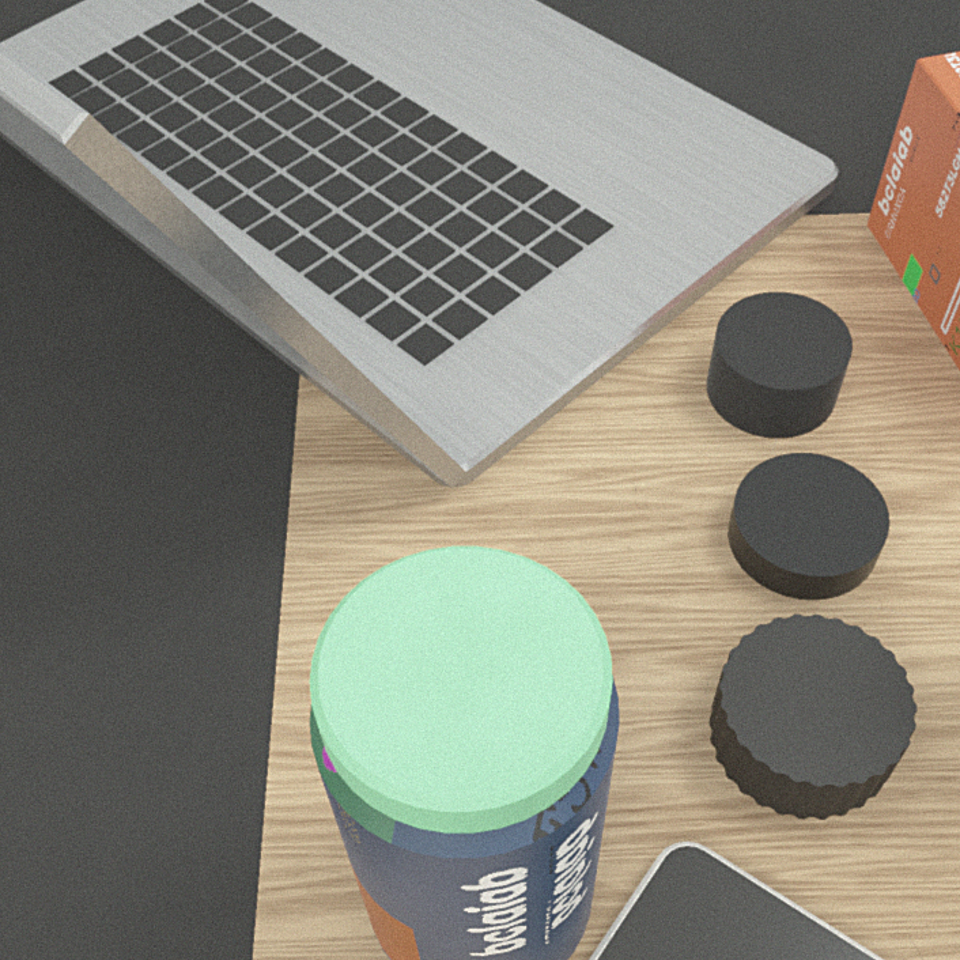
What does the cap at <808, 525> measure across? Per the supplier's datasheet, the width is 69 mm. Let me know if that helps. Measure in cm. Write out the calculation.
Real size = 6.9 cm, as given
There's nothing to calculate: the width is 6.9 cm.
